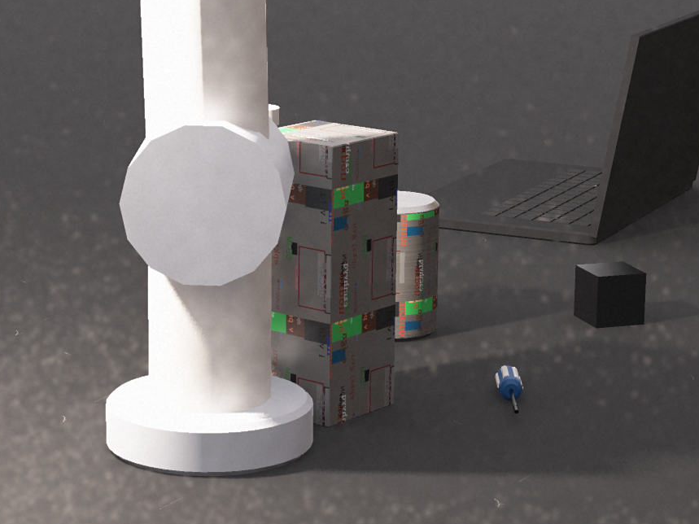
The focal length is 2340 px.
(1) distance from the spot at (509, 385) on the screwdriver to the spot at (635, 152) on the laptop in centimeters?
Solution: 60 cm.
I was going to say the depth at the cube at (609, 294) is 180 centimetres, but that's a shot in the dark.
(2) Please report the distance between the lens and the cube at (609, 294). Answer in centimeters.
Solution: 192 cm.
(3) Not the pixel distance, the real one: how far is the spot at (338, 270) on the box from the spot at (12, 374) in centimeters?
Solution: 29 cm.
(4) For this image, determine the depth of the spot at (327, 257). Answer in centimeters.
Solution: 162 cm.
